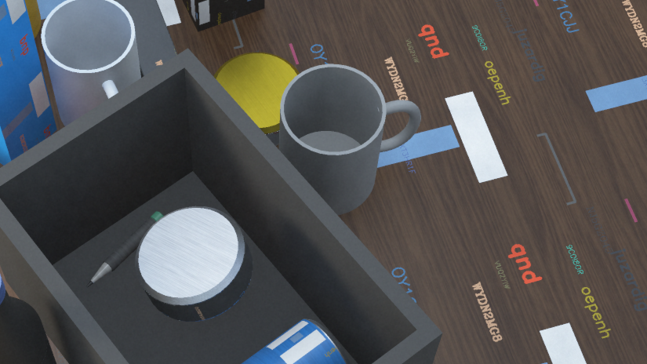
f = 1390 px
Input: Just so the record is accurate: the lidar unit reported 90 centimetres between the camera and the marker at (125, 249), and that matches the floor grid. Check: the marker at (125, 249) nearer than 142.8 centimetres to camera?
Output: Yep
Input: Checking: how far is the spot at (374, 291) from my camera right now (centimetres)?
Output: The distance between the lens and the spot at (374, 291) is 77.5 centimetres.
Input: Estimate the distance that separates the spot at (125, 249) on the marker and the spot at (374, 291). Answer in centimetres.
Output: The straight-line distance between the spot at (125, 249) on the marker and the spot at (374, 291) is 20.2 centimetres.
